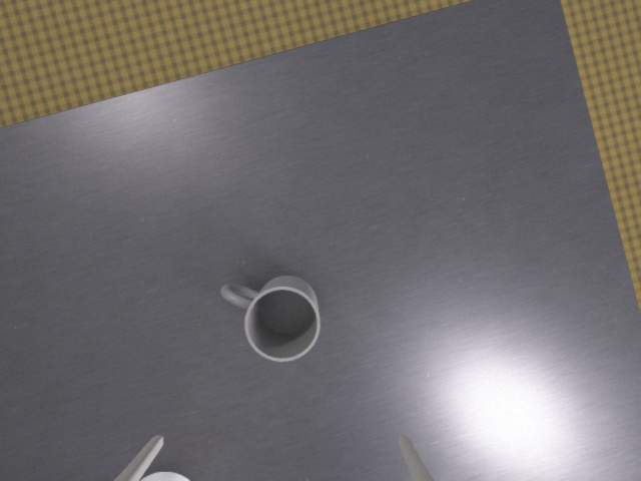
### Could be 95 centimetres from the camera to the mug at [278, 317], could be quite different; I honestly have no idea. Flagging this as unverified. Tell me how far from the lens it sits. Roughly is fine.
I'd say 45 centimetres.

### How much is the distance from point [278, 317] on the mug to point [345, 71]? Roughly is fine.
Roughly 30 centimetres.

